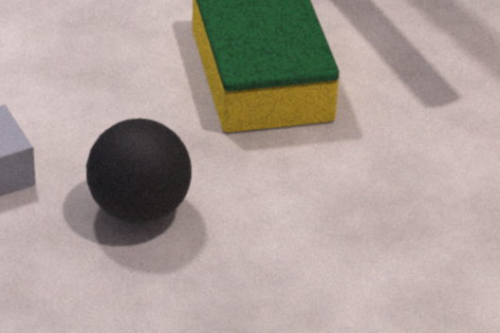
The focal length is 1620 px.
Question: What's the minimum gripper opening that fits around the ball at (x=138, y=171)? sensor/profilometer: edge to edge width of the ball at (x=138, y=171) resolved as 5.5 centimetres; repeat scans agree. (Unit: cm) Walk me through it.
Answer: Real span ≈ 5.5 cm (as stated)
Answer: 5.5 cm
